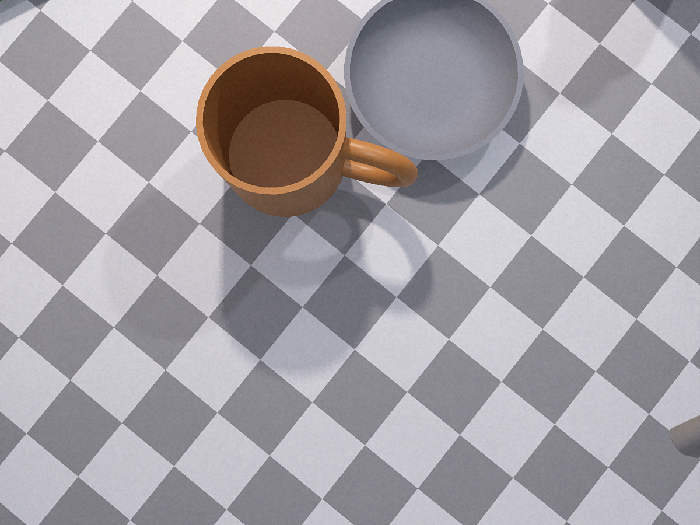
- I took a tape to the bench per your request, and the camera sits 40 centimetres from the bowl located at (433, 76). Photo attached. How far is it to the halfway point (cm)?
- 20 centimetres
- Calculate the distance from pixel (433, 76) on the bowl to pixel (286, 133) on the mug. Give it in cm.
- 8.6 centimetres
